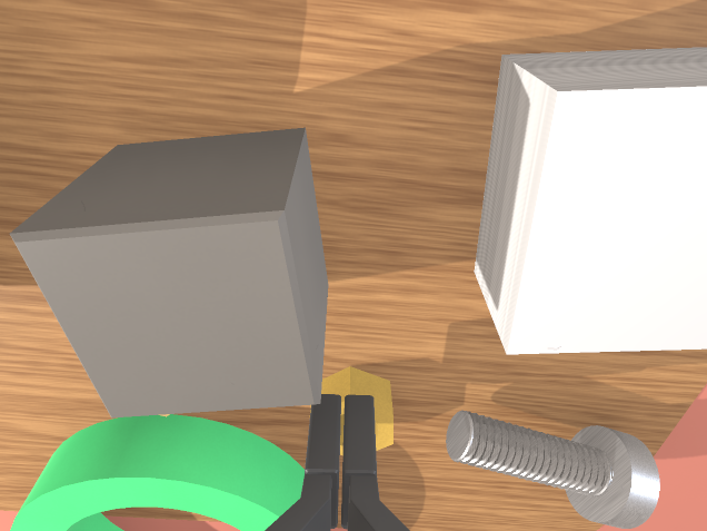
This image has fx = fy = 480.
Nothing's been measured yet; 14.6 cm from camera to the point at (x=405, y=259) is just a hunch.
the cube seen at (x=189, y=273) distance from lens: 8 cm
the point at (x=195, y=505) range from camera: 15.4 cm
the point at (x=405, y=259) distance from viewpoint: 13.2 cm
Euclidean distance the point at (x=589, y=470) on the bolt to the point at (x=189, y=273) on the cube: 14 cm
